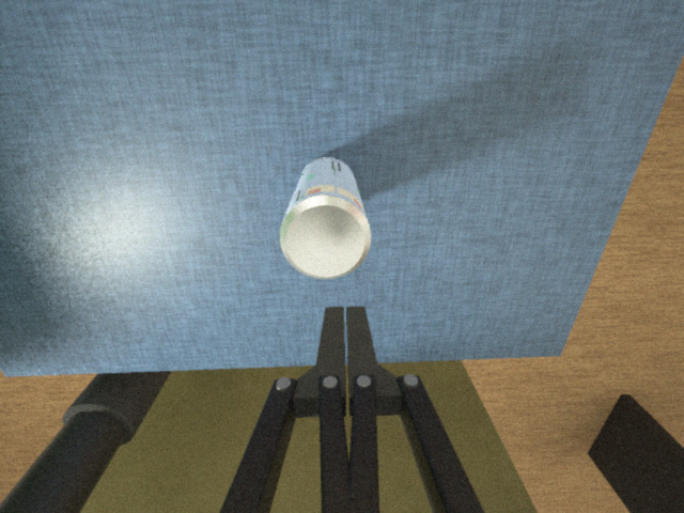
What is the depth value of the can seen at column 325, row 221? 171 mm
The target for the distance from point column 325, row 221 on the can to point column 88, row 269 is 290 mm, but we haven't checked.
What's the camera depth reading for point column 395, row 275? 345 mm
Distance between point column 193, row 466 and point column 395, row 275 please 526 mm
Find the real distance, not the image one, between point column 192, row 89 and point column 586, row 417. 2586 mm
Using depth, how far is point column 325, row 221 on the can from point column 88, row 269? 306 mm
